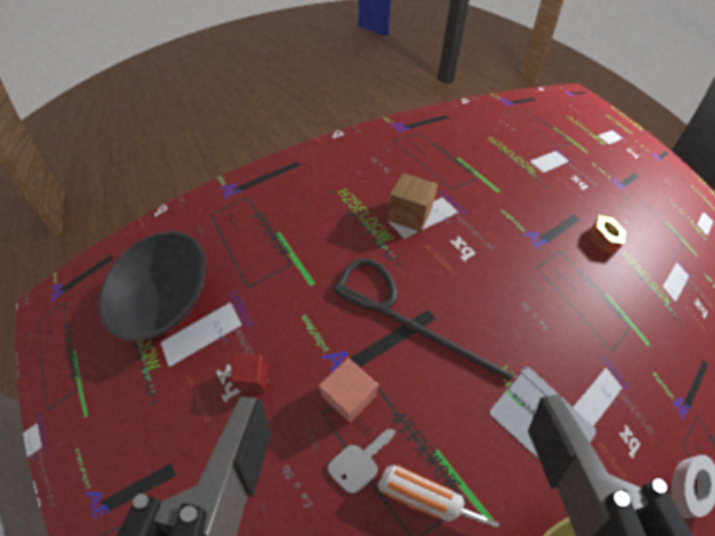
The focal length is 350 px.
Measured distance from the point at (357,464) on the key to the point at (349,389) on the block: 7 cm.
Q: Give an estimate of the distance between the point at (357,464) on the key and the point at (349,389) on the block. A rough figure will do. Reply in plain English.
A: Straight line: 7 cm.
